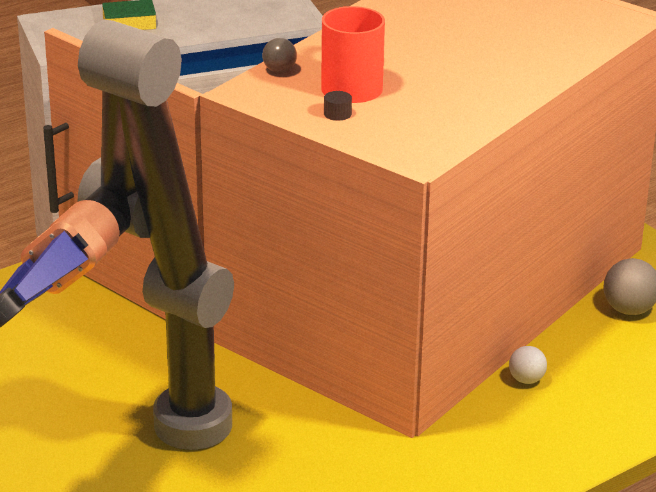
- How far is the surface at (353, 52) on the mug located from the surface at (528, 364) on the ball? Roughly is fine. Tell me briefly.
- About 0.4m, straight-line.
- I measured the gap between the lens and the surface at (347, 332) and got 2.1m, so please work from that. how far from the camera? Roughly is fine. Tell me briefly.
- Depth: 2.1m.
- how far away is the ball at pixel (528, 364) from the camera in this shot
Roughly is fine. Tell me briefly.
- Depth: 2.2m.
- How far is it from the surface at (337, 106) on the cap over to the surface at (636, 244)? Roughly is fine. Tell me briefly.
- 0.6m
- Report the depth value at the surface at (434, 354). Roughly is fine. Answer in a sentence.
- The camera is 2.1m from the surface at (434, 354).
